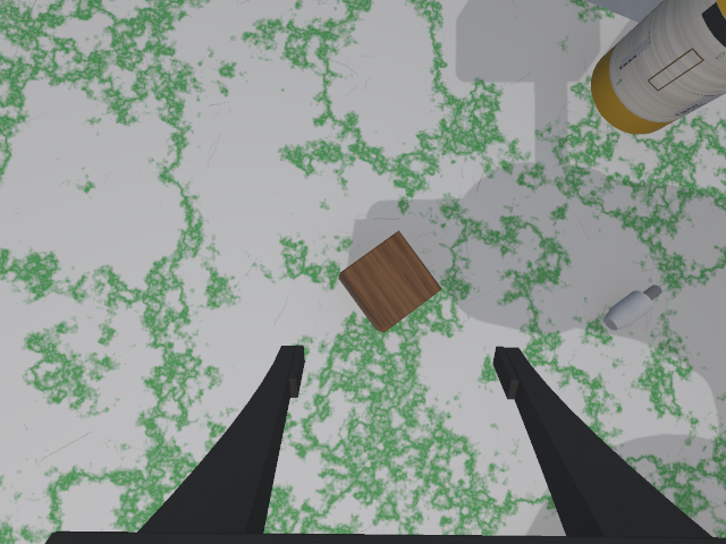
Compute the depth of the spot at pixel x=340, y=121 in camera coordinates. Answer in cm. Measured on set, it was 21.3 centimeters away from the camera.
21.3cm
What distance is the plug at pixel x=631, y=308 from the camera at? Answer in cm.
About 20.4cm
